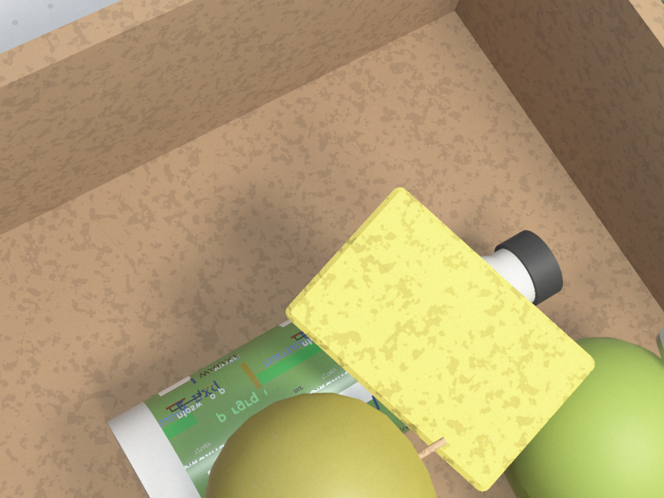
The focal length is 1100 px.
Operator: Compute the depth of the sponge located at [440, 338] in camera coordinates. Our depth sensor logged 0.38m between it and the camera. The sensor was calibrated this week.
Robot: 0.38m.
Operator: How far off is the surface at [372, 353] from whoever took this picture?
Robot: Roughly 0.38m.
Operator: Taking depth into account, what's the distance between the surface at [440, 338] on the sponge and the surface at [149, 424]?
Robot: Roughly 0.11m.
